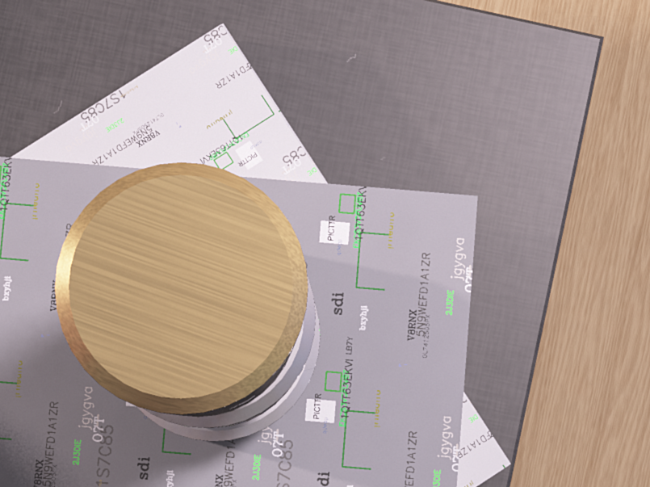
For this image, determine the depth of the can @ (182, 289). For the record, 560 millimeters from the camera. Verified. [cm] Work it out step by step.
Depth = 56.0 cm (from the question)
No estimate is needed, so the answer is 56.0 cm.
